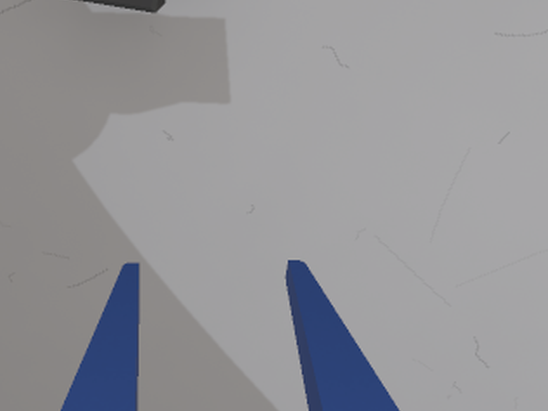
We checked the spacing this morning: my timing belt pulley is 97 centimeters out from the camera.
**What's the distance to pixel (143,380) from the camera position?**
24.6 centimeters

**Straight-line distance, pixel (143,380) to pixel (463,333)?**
11 centimeters

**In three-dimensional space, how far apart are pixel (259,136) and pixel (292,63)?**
2.5 centimeters

